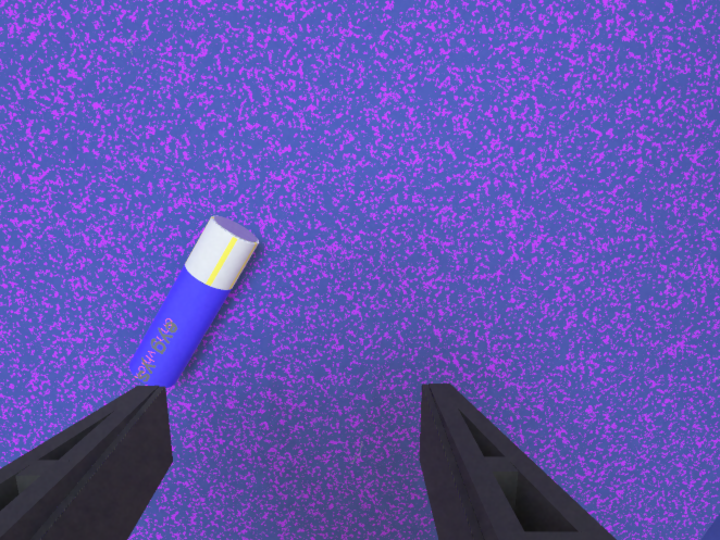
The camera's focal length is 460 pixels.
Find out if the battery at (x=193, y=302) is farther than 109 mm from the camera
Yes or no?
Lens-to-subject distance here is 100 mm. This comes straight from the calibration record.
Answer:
No.
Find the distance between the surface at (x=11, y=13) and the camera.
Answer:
96 mm.
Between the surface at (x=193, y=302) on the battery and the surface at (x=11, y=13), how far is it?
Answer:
72 mm.
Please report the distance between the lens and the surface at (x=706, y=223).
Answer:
111 mm.
